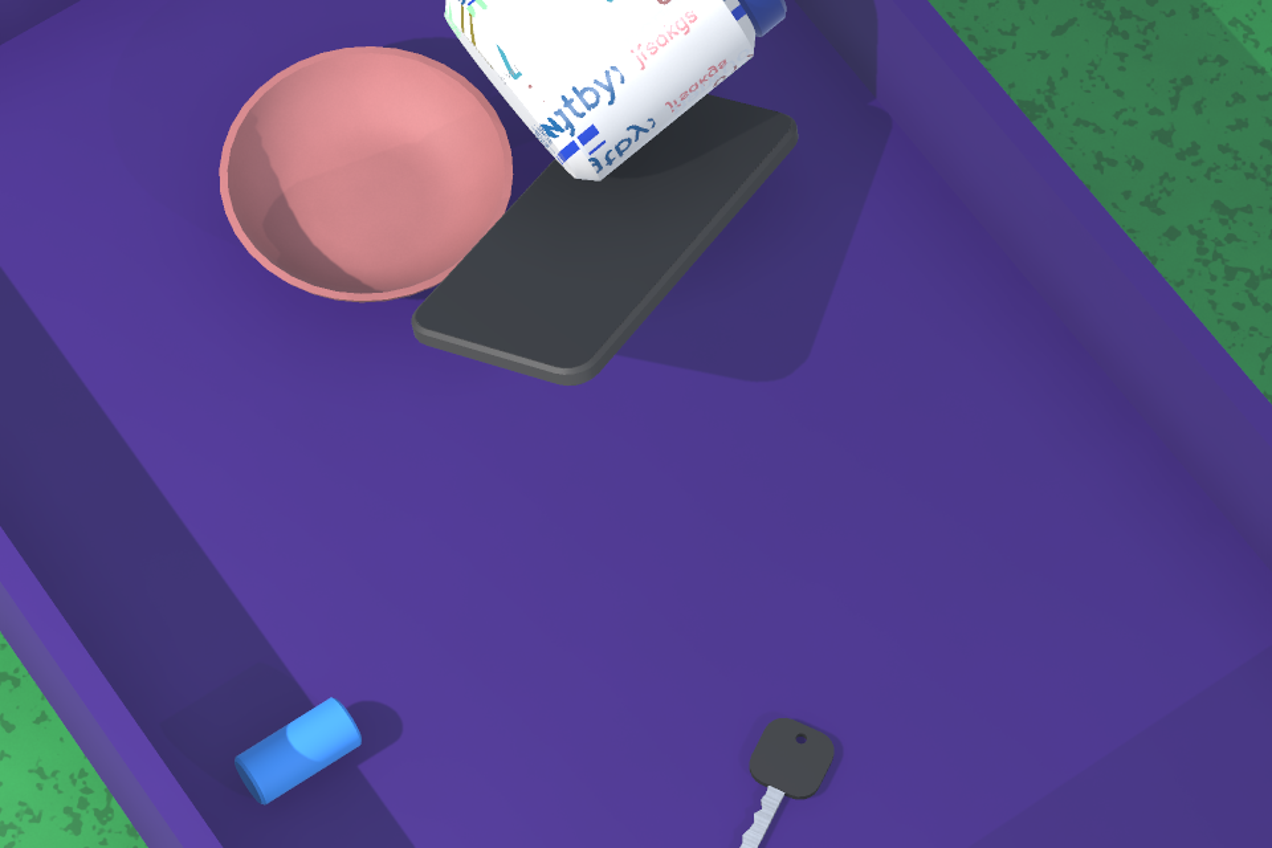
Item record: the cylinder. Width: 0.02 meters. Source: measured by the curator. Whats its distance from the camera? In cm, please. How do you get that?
Physical size ≈ 2.0 cm, as given
Edge pixels: (284, 728), (312, 774)
Apparent size = √((312 - 284)² + (774 - 728)²) = 54 px
Focal length ≈ 4170 px
Distance from the camera = focal length × physical size / apparent size = 4170 × 2.0 / 54 = 154.4 cm
